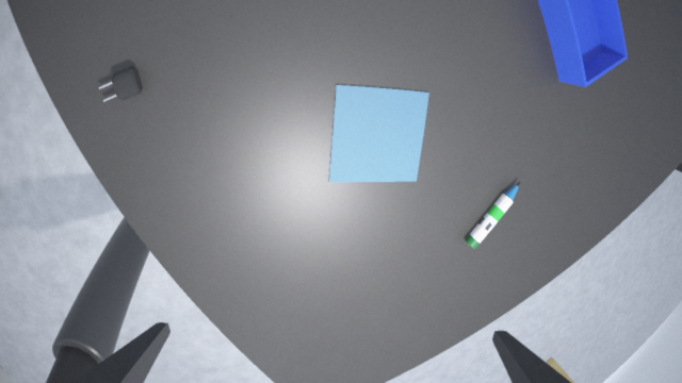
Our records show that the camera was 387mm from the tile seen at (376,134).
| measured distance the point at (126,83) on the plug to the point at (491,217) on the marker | 478mm |
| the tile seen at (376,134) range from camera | 387mm |
